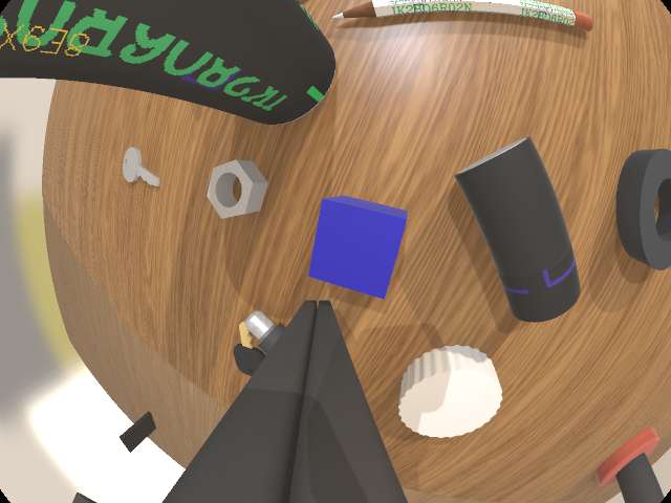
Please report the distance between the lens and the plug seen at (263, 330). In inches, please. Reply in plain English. Approximately 4.9 inches.
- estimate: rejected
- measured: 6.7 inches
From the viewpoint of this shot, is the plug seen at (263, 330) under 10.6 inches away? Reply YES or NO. YES.
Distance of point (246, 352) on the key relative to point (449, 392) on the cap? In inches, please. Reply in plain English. It comes to 6.5 inches.
